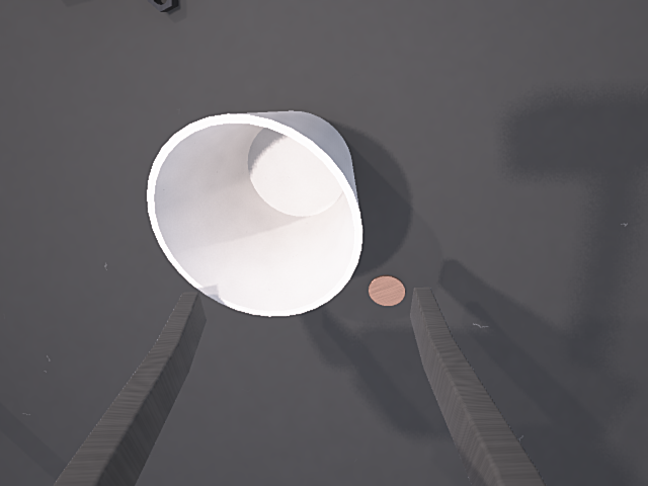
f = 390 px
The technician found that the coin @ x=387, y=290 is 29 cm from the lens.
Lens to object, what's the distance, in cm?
29
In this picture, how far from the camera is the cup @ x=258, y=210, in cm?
26
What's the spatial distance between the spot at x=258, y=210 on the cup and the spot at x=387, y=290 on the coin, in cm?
11
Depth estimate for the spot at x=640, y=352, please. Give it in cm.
28
